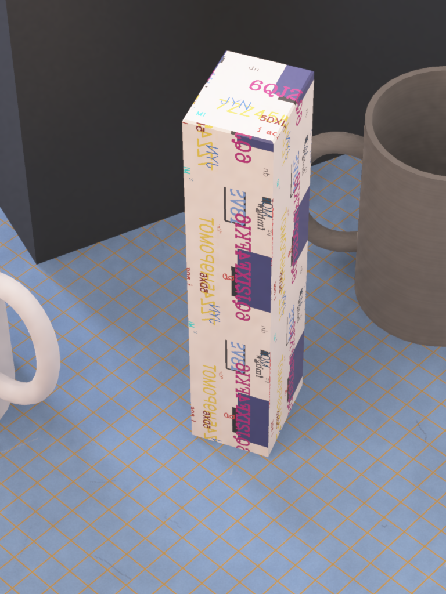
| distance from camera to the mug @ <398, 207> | 30.9 inches |
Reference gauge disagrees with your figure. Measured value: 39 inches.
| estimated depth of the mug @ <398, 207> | 39 inches |
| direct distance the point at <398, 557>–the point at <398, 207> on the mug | 7.6 inches |
